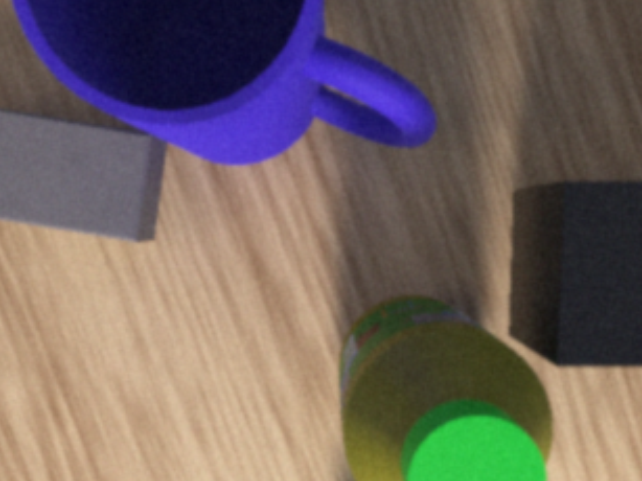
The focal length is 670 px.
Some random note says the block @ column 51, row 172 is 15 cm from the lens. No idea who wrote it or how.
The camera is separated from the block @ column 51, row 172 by 23 cm.
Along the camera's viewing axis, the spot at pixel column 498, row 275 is 25 cm out.
